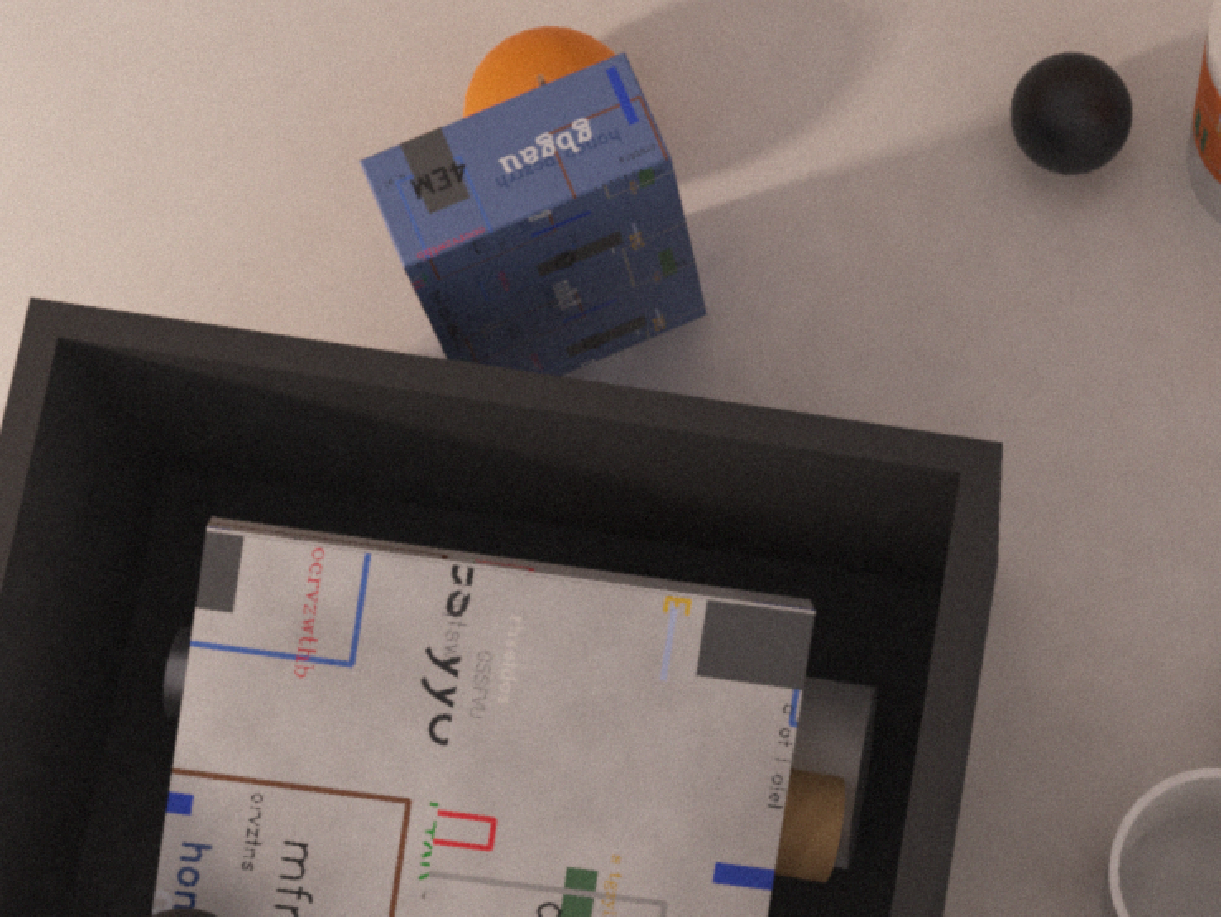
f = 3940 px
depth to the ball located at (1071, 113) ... 135 cm.
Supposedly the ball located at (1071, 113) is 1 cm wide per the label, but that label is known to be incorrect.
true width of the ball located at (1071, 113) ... 4 cm.
